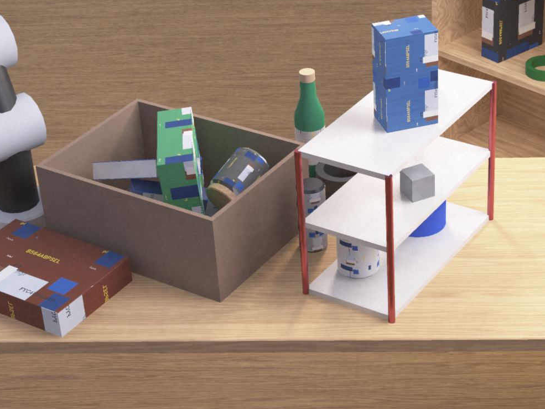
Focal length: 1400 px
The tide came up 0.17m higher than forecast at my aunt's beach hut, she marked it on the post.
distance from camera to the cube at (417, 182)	2.39m
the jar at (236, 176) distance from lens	2.53m
